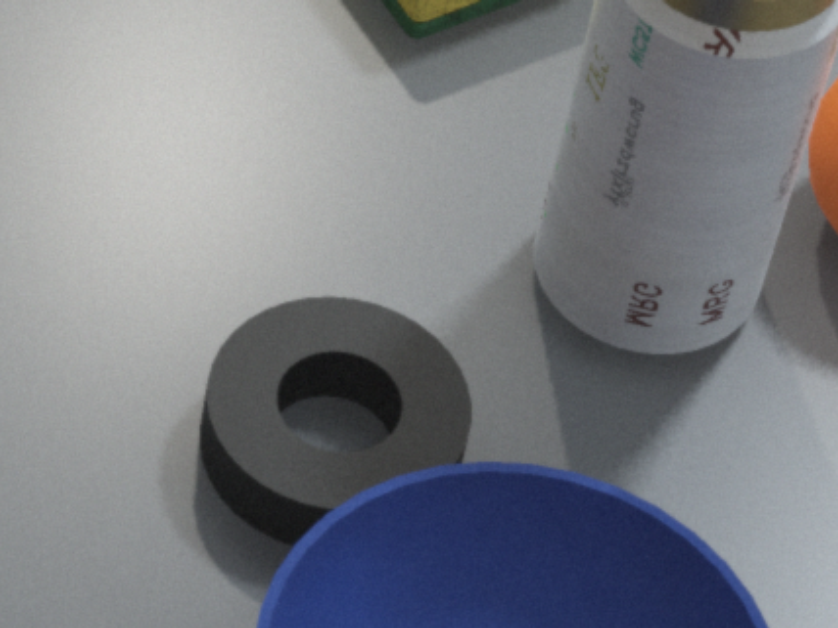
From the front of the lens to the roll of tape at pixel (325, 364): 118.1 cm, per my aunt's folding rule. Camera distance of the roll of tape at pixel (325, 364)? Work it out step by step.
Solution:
Distance from the camera ≈ 118.1 cm (from the question)
No estimate is needed, so the answer is 118.1 cm.
